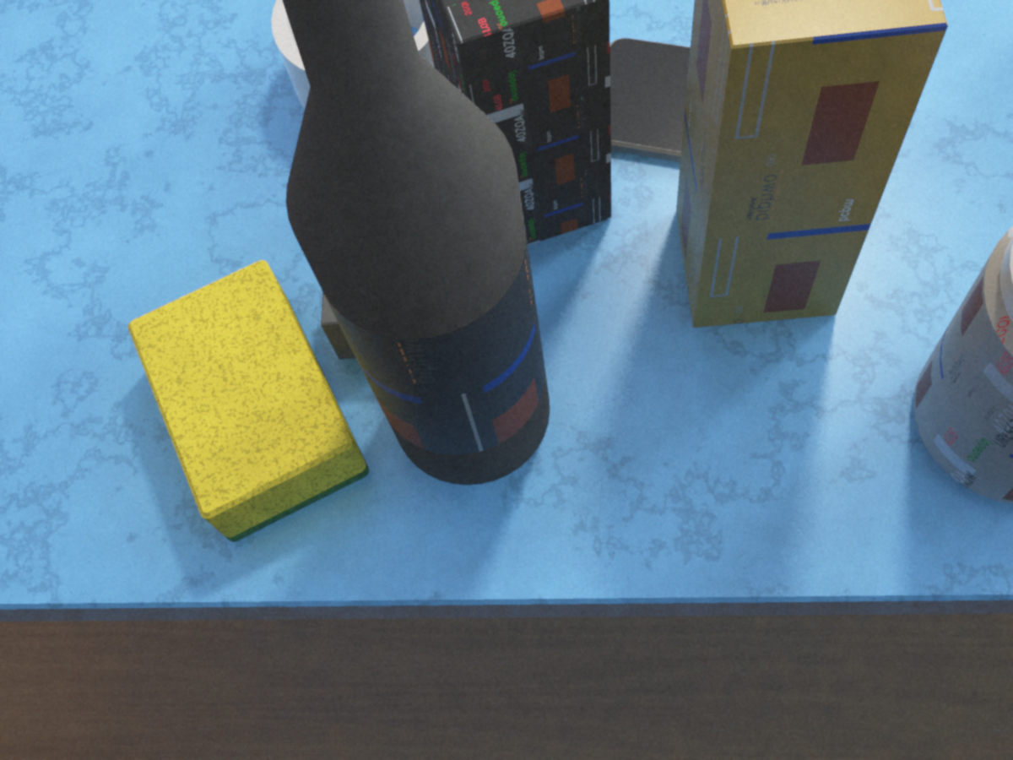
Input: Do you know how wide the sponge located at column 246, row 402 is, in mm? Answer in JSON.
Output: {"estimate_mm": 74}
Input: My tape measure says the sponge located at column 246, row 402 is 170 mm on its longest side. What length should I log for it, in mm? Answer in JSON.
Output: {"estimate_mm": 170}
